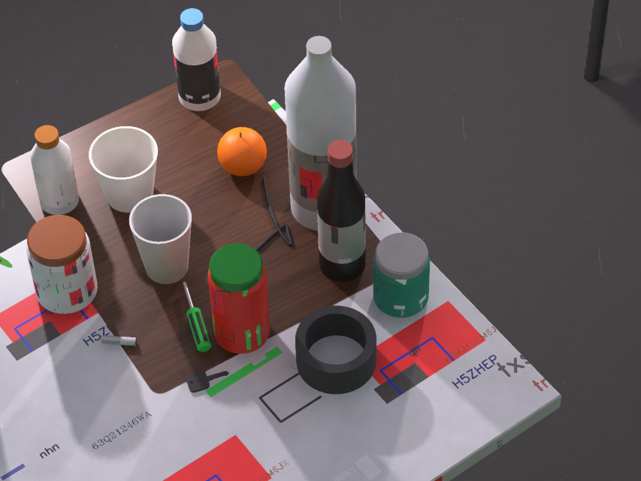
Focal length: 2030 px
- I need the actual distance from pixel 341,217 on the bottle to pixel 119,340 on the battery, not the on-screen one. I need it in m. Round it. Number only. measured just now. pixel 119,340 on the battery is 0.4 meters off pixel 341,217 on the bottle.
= 0.4
